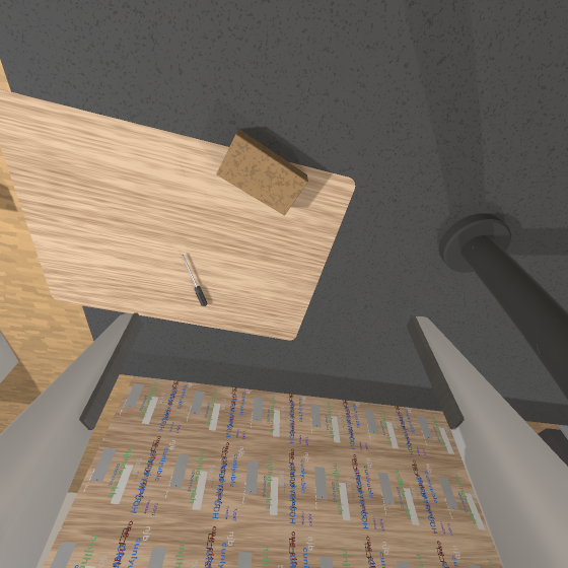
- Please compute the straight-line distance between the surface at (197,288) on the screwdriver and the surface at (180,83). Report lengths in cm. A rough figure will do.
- 28 centimetres
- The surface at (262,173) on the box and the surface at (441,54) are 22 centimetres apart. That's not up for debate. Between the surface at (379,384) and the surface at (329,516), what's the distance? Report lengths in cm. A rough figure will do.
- 34 centimetres
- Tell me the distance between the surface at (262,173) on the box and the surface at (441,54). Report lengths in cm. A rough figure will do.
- 22 centimetres
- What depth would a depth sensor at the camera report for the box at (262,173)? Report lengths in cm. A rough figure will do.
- 35 centimetres
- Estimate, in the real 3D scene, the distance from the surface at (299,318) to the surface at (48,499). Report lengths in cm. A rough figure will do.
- 49 centimetres
